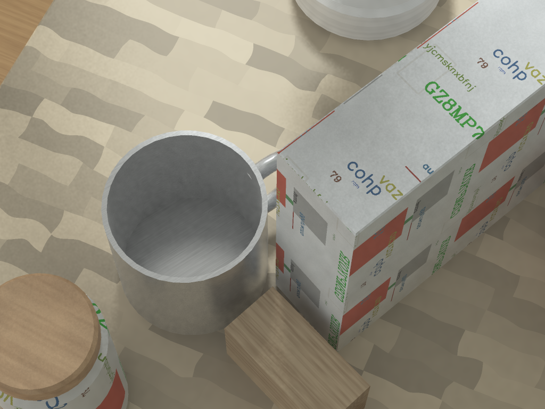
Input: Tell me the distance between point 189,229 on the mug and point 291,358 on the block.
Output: 12.1cm
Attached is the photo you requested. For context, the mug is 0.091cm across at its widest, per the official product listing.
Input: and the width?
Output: That 0.091cm doesn't fit this picture. I'd estimate 9.2cm.
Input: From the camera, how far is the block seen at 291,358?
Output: 69.9cm
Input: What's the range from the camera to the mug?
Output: 77.7cm
